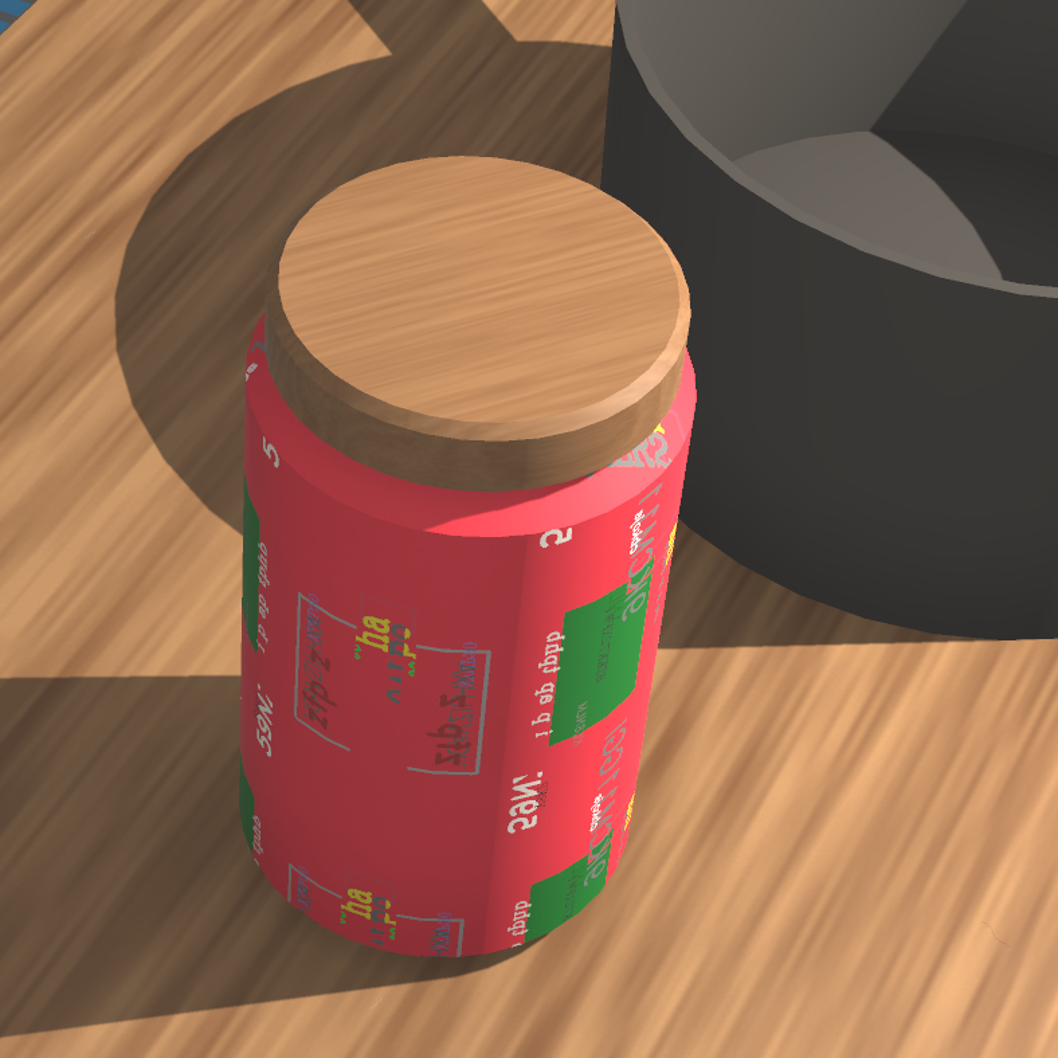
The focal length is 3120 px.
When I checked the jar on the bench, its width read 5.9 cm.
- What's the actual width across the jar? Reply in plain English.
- 5.9 cm
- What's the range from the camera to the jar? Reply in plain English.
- 40.4 cm.
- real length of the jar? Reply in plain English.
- It's 12 cm long.
